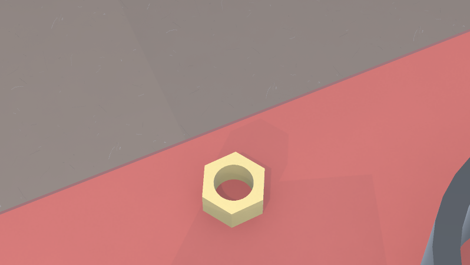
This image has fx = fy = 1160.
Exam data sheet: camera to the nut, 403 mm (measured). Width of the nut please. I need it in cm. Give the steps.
Distance from the camera = 40.3 cm, as given
Opposite edges: (202, 188), (263, 191)
Size in the image = √((263 − 202)² + (191 − 188)²) = 61 px
Actual size = distance from the camera × size in the image ÷ focal length = 40.3 × 61 ÷ 1160 = 2.1 cm
